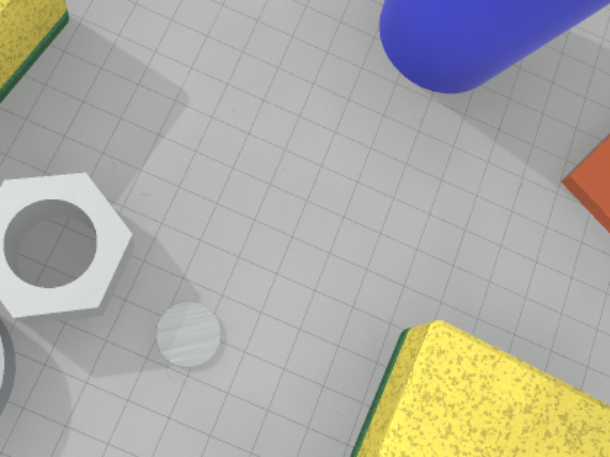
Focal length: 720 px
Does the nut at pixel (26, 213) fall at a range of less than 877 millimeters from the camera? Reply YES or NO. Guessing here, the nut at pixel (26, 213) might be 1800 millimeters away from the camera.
YES.
